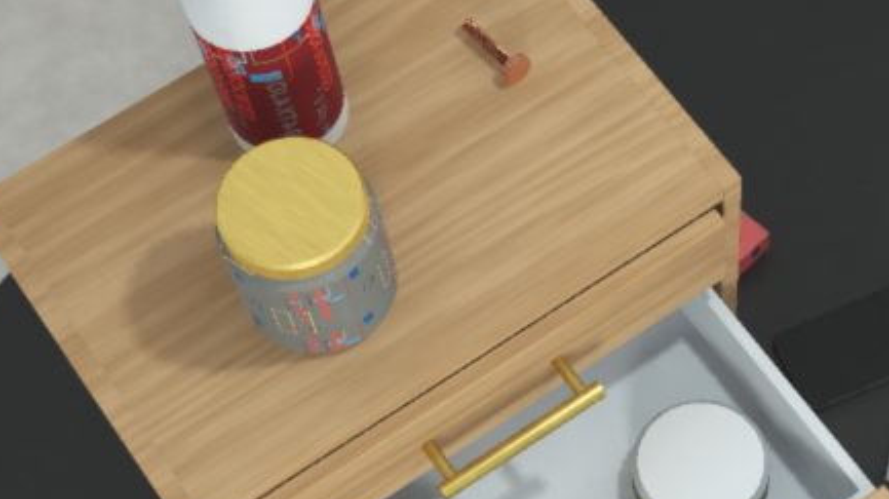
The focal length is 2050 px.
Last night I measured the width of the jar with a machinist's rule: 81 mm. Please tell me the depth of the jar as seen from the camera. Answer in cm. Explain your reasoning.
True size = 8.1 cm (your figure)
Edge pixels: (231, 269), (381, 219)
Apparent size = √((381 − 231)² + (269 − 219)²) = 158 px
Distance from the camera = focal length × true size / apparent size = 2050 × 8.1 / 158 = 105.1 cm
